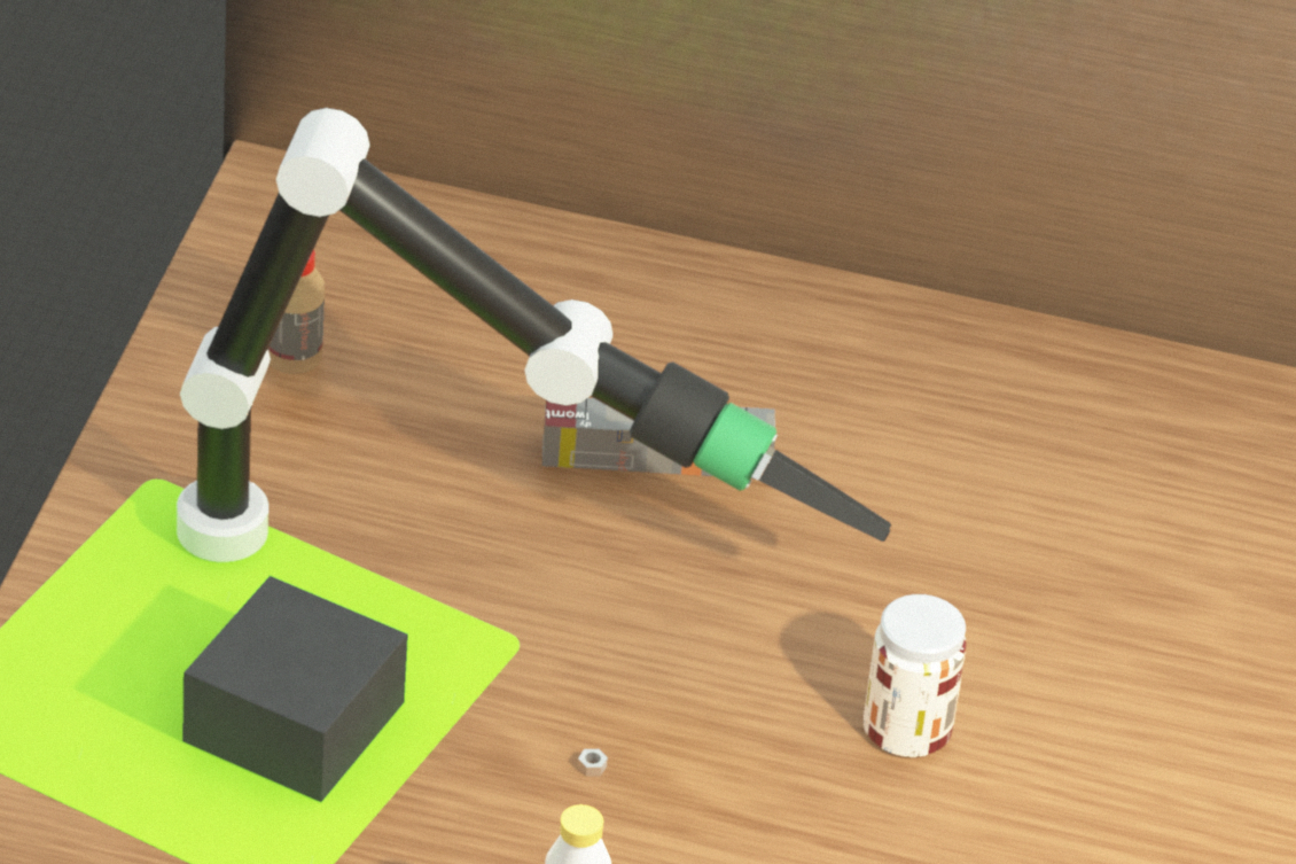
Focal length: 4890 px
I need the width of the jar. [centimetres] 7 centimeters.
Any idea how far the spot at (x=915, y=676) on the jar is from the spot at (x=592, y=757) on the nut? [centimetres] 26 centimeters.
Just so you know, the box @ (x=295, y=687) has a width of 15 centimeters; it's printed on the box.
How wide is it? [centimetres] 15 centimeters.
